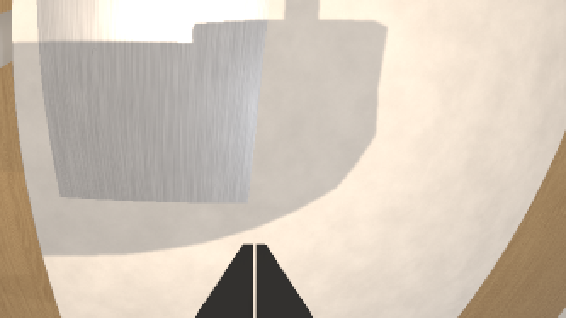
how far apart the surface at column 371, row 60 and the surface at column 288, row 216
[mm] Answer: 231
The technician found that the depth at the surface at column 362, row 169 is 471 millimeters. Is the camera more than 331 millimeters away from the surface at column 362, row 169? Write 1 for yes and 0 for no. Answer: 1
